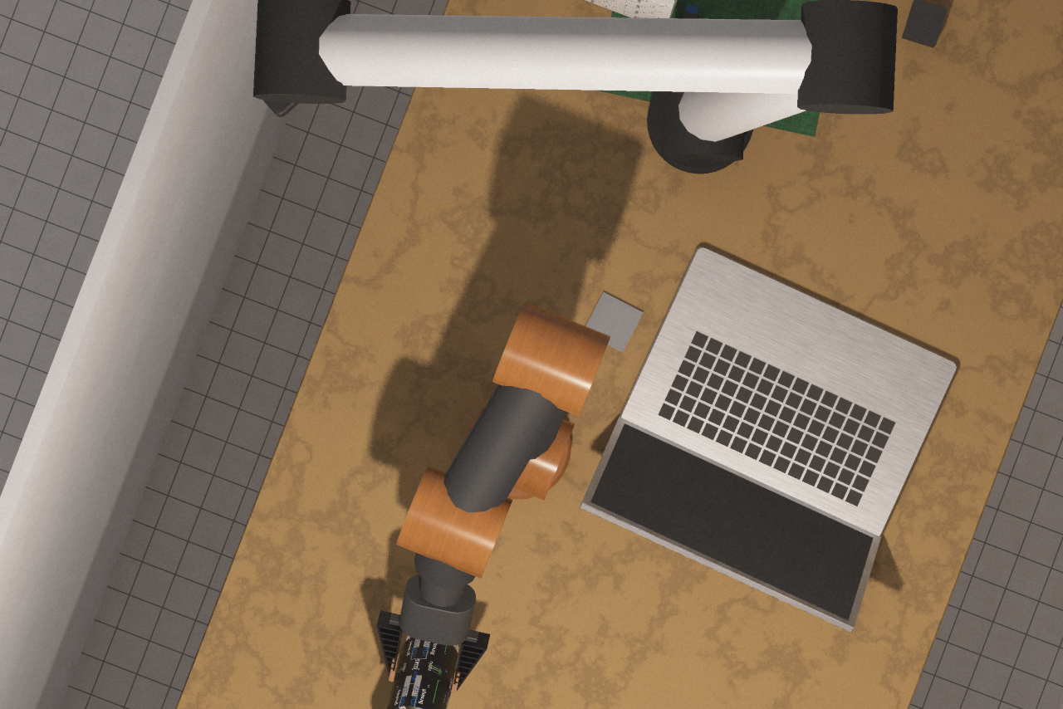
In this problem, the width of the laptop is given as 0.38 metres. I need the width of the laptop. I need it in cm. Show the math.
Physical span ≈ 38.0 cm (from the question)
There's nothing to calculate: the width is 38.0 cm.
